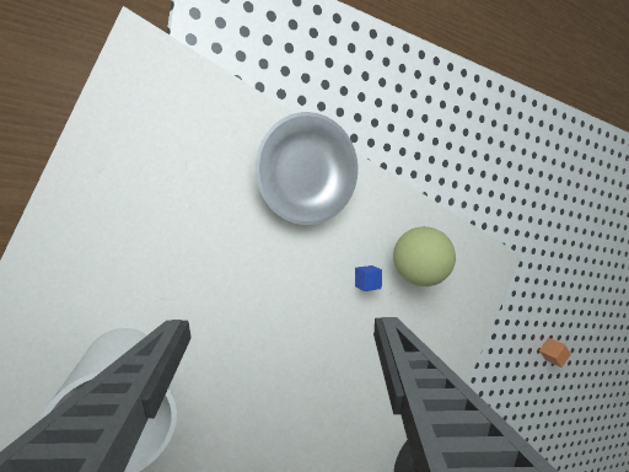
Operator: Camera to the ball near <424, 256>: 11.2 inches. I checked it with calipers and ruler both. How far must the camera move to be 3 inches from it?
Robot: 8.2 inches
